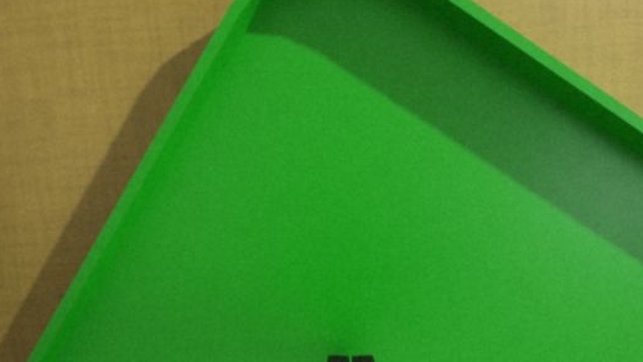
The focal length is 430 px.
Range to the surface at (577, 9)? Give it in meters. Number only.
0.148

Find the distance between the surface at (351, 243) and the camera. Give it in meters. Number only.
0.154

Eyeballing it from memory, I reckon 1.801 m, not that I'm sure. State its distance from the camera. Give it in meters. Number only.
0.154

